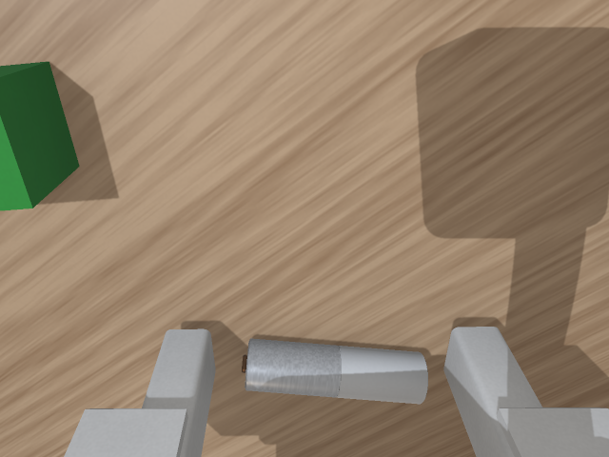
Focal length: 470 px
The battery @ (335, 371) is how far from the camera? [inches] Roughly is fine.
Approx. 5 inches.
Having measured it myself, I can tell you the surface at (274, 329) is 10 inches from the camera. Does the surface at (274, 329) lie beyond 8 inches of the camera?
Yes.
